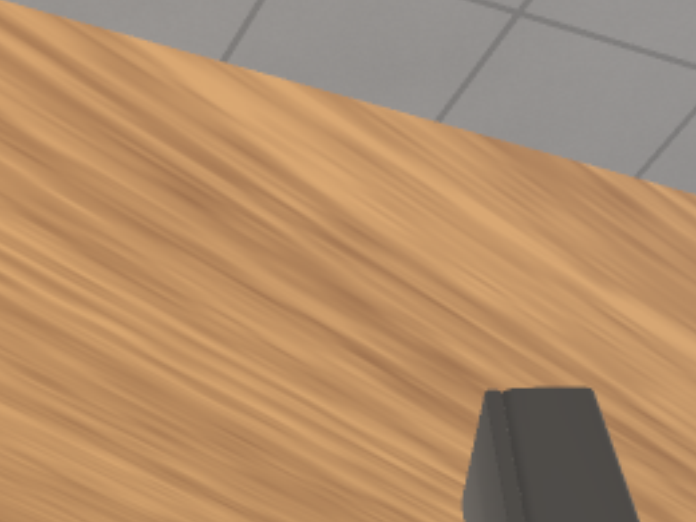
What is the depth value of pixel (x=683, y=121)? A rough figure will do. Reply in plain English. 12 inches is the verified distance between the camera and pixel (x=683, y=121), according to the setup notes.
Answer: Using the given value, 12 inches.
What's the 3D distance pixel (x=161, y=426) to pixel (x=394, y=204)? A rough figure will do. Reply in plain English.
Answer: I get 3 inches.
